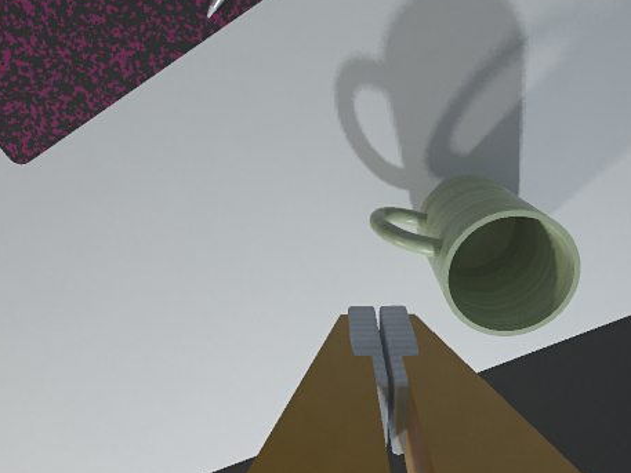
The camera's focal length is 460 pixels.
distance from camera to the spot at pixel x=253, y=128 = 29.4 cm
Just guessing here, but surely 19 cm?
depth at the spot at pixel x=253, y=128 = 29.4 cm
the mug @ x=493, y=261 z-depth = 30.4 cm
